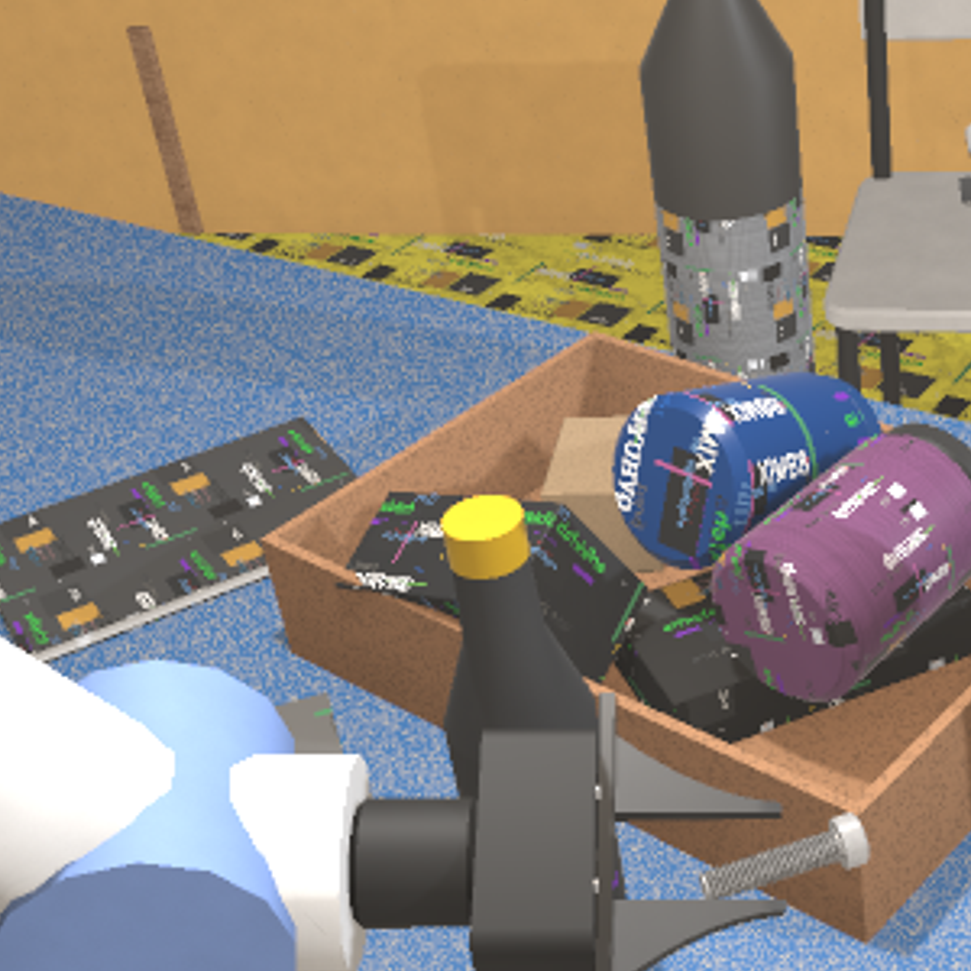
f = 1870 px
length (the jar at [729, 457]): 12.7 cm
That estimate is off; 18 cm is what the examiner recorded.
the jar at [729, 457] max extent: 18 cm
